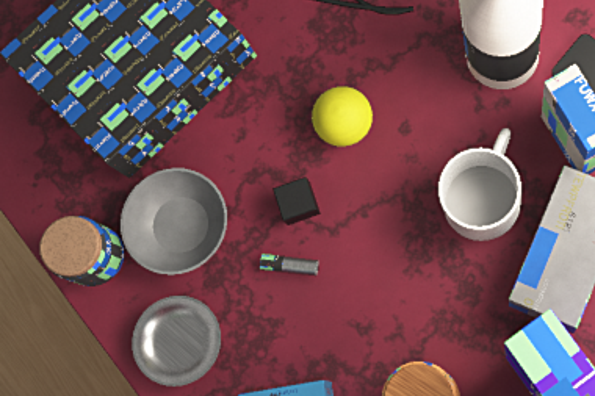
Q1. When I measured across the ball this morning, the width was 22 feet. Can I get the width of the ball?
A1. About 0.2 feet, going by the photo. Is 22 feet a typo?

